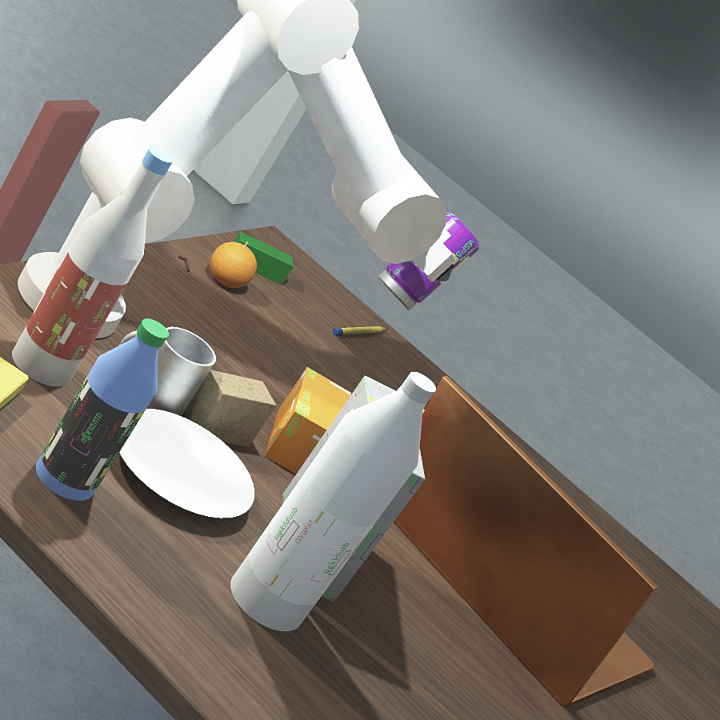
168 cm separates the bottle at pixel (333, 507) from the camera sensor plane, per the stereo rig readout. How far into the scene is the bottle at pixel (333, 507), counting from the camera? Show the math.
Depth ≈ 168.0 cm (given)
So the depth is 168.0 cm.
